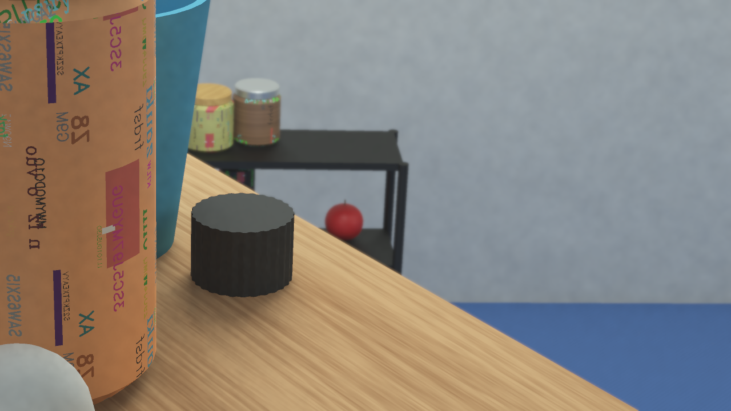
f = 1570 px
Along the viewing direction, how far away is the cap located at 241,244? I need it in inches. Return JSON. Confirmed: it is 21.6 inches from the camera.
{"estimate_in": 21.6}
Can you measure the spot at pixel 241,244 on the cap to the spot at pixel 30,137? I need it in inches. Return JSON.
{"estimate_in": 5.1}
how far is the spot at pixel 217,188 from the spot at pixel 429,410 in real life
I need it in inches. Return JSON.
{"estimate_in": 7.6}
